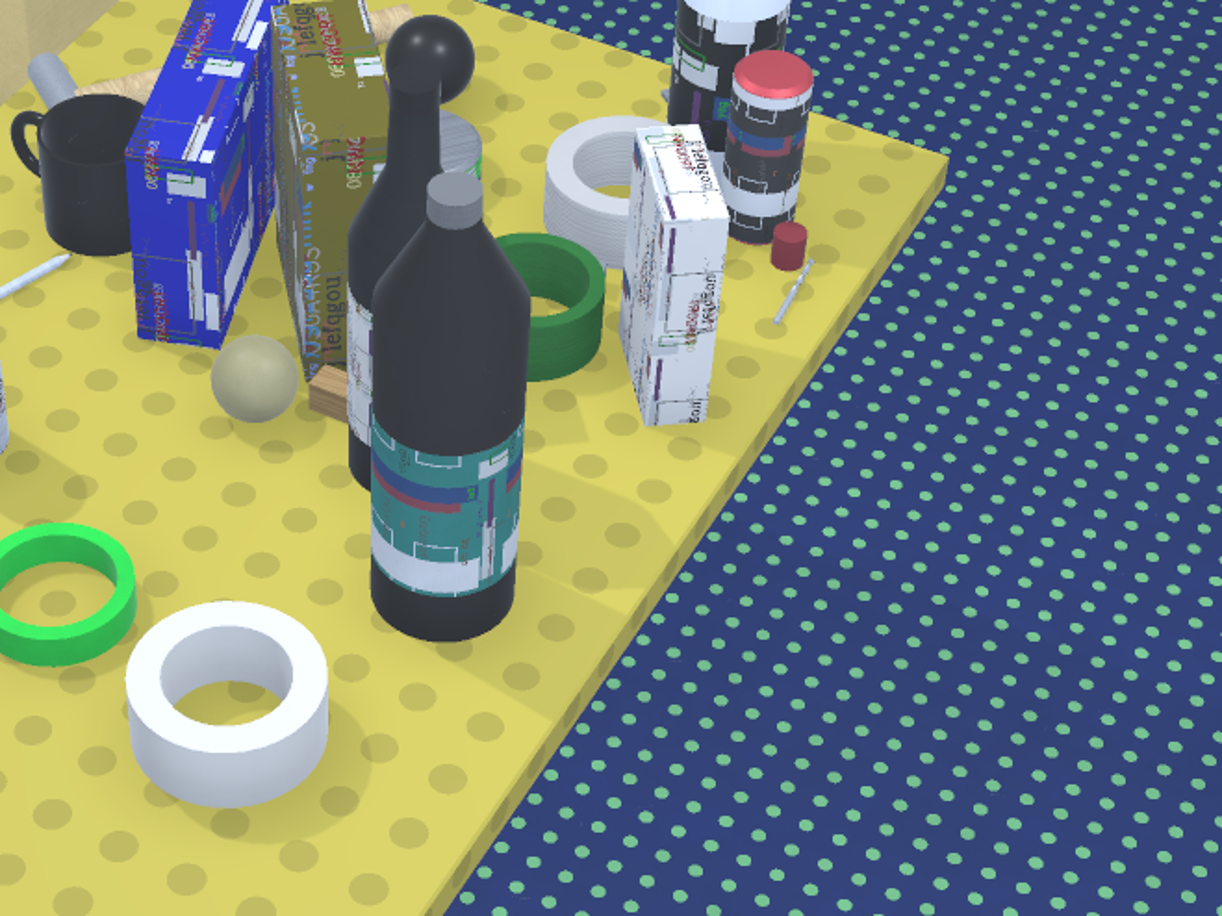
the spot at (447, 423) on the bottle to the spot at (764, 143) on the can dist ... 0.44 meters
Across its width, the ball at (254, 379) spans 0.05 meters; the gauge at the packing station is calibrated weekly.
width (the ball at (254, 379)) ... 0.05 meters
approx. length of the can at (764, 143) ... 0.13 meters
